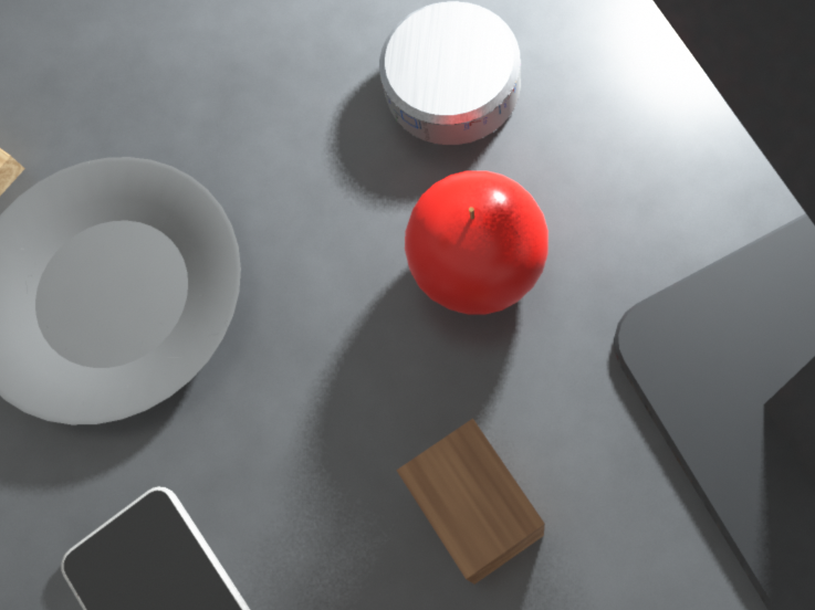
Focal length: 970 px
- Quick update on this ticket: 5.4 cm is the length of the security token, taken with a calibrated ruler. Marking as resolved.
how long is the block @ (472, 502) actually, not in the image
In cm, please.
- 6.5 cm
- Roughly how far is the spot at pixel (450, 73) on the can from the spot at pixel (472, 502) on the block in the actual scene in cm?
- 25.6 cm
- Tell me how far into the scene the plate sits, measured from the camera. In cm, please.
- 58.1 cm
